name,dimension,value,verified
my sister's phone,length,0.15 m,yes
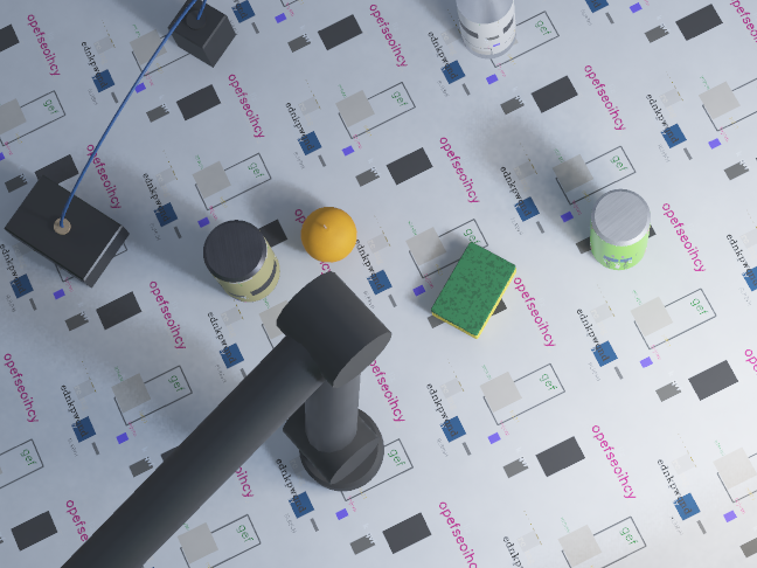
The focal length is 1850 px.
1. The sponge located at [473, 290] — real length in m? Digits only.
0.1
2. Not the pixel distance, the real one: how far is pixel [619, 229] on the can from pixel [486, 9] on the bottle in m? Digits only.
0.29
